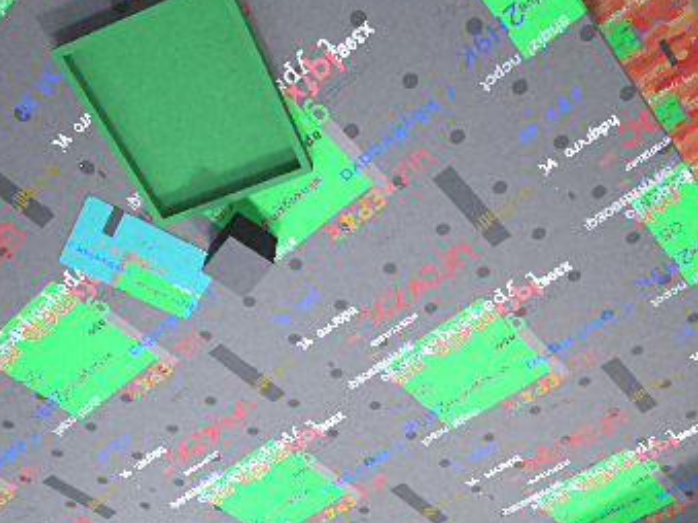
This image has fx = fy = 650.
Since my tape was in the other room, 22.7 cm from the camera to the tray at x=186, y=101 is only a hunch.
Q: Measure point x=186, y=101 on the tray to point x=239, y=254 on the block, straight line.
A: Straight line: 8.7 cm.
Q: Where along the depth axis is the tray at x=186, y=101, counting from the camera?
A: Around 35 cm.
